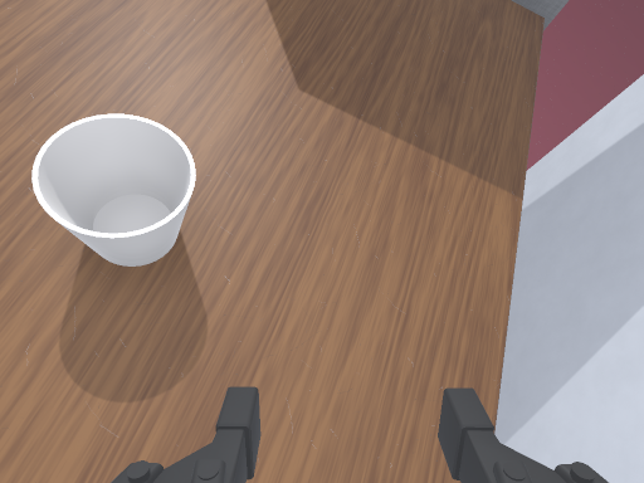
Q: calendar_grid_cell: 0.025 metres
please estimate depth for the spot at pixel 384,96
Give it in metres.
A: 0.45 metres
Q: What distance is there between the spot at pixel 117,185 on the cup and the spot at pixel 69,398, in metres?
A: 0.15 metres
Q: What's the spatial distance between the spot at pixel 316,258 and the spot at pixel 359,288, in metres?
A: 0.04 metres
